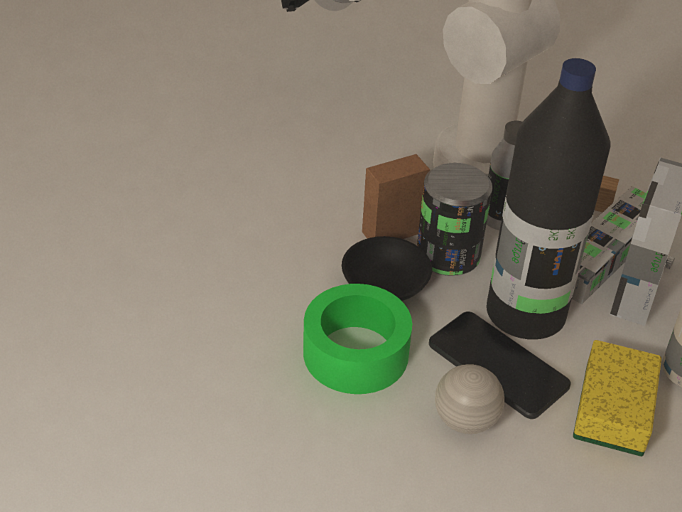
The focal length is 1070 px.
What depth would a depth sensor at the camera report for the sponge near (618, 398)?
103.3 cm.
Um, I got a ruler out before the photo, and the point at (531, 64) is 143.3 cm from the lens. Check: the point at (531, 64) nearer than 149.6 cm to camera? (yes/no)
Yes.
